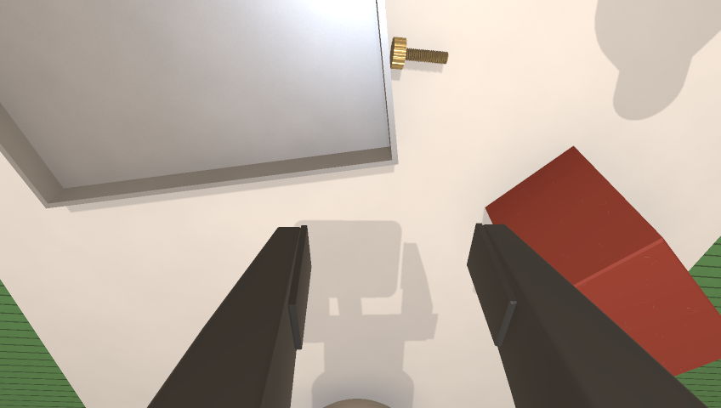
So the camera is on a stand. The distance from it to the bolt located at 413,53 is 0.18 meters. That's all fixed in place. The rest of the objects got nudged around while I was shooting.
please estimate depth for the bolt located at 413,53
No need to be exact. 0.18 meters
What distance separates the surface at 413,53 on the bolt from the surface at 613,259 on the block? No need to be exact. 0.13 meters
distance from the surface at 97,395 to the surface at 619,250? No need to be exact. 0.47 meters
